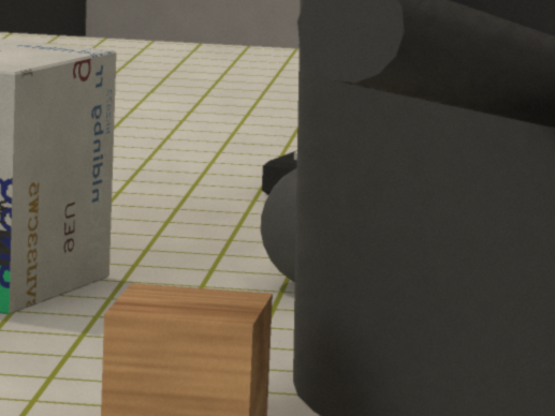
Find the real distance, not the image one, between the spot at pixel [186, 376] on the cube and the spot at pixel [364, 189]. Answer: About 7.3 centimetres.
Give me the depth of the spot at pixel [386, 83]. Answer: About 54.9 centimetres.
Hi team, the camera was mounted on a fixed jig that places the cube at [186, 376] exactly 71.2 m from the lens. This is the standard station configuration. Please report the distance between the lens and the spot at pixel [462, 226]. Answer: About 71.6 centimetres.
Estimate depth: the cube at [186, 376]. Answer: Roughly 71.2 centimetres. The 71.2 m figure must have the wrong number or unit.
